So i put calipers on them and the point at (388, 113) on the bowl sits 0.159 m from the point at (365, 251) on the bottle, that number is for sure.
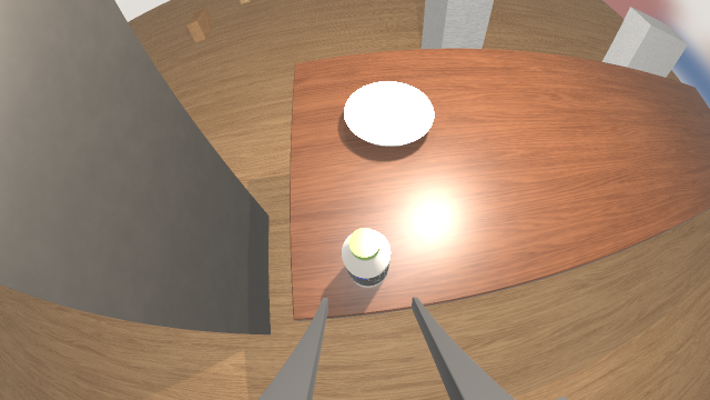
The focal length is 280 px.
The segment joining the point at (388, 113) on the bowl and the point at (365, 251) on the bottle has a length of 0.159 m.
